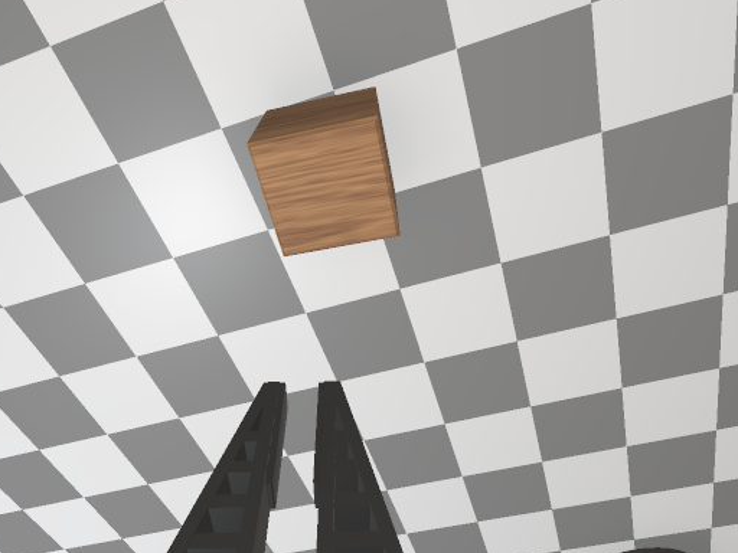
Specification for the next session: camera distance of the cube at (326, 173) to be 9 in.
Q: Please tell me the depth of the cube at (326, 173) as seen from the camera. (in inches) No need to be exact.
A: 7 in
